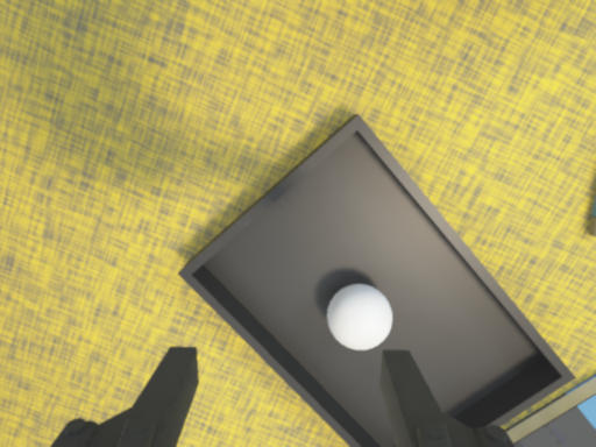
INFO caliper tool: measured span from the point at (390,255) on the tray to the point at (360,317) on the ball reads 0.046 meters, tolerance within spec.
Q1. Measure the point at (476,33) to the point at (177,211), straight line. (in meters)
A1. It comes to 0.19 meters.

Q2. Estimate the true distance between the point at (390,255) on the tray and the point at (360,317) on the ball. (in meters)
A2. The answer is 0.046 meters.

